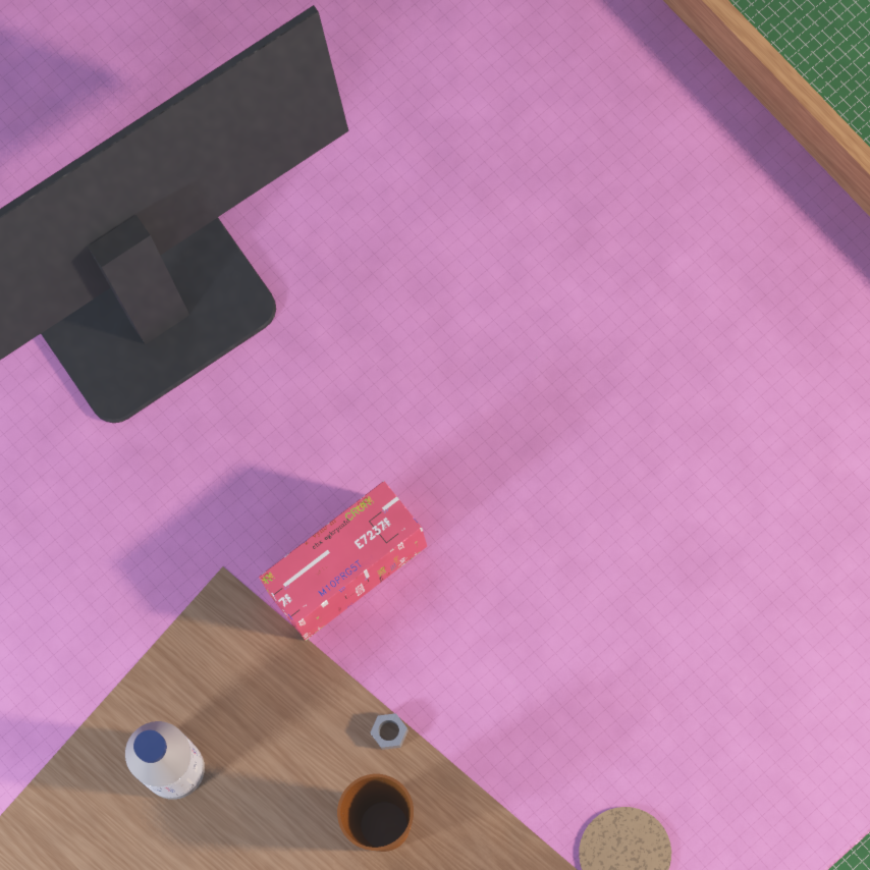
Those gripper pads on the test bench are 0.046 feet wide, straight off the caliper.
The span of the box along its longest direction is 0.5 feet.
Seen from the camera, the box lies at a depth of 9.7 feet.
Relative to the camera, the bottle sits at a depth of 9.4 feet.
